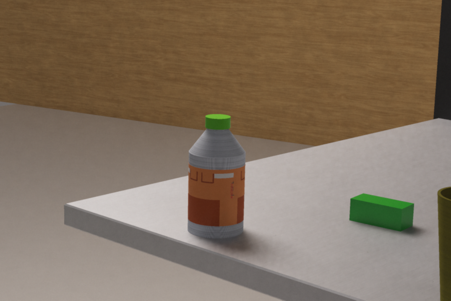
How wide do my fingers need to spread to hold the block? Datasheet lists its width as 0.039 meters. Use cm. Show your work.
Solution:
Real size ≈ 3.9 cm (given)
So the width is 3.9 cm.
